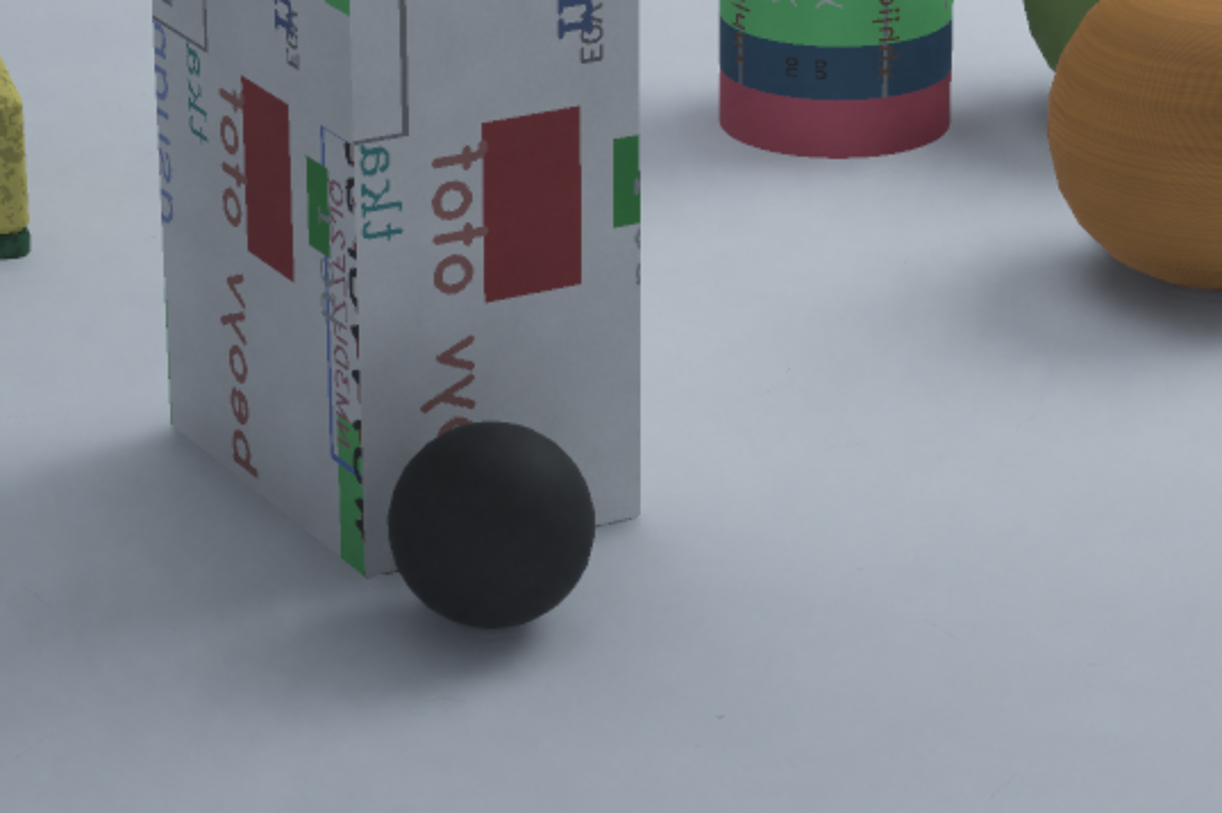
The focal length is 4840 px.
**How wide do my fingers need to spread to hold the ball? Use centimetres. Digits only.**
3.9

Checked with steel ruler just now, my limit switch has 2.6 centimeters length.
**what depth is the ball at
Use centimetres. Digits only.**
90.9

